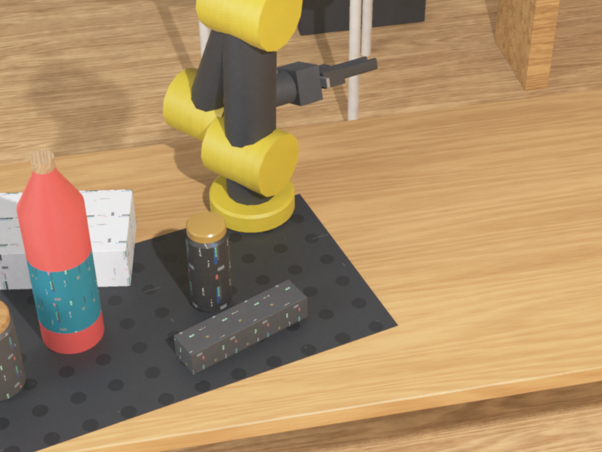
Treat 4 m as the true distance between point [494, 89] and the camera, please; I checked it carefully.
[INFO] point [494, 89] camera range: 4 m
